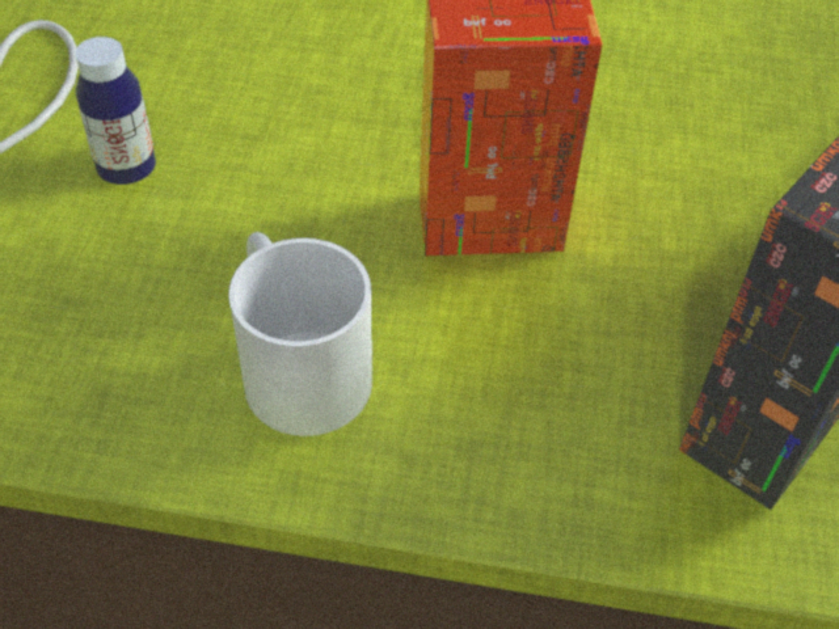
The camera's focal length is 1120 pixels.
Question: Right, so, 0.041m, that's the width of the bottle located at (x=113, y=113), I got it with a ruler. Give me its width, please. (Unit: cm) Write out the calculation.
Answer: Real span = 4.1 cm (given)
So the width is 4.1 cm.
